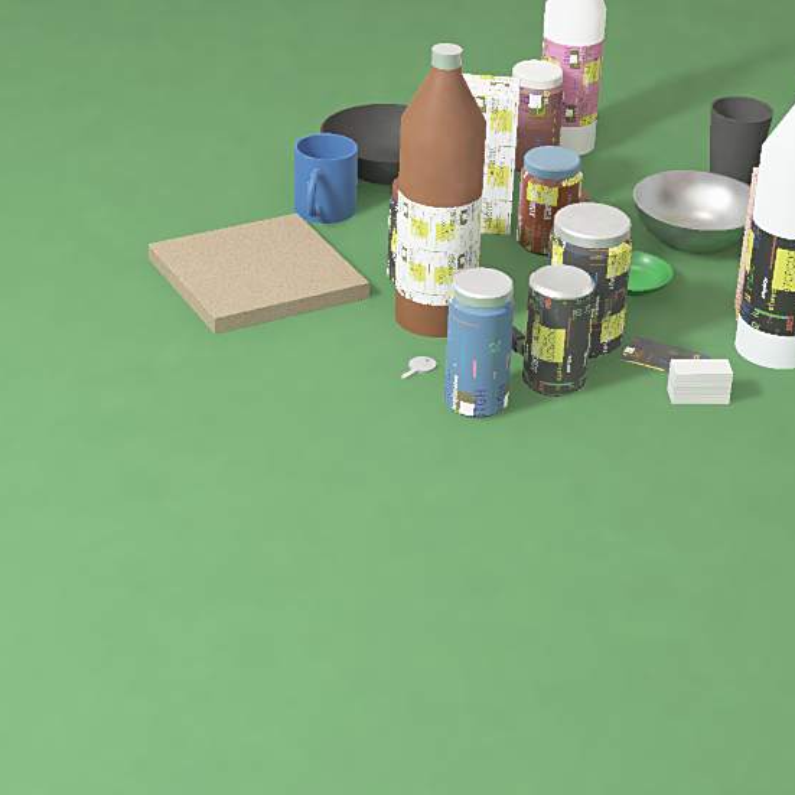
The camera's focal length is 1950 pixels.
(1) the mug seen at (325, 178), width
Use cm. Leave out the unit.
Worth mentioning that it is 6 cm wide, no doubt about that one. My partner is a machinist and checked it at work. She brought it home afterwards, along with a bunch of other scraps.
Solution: 6
